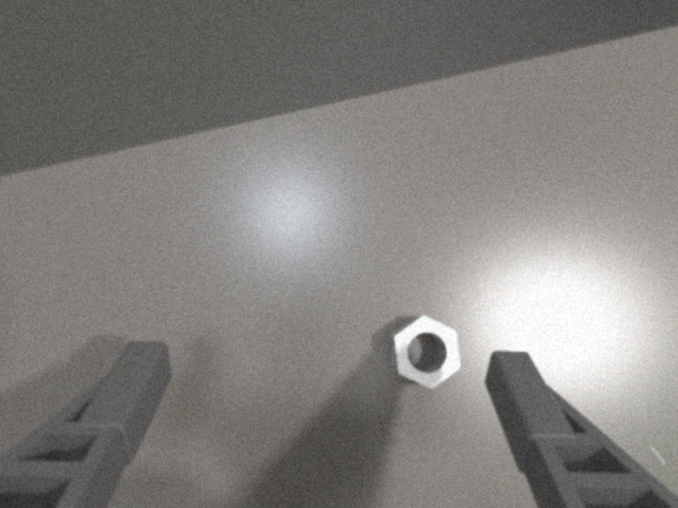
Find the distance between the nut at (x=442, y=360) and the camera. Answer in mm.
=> 149 millimeters.
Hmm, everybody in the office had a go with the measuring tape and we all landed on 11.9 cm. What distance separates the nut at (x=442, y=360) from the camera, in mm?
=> 119 millimeters.
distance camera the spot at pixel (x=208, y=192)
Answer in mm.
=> 126 millimeters.
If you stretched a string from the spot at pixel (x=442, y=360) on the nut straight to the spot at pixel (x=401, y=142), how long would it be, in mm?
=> 60 millimeters.
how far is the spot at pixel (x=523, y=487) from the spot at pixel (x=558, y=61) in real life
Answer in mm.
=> 120 millimeters.
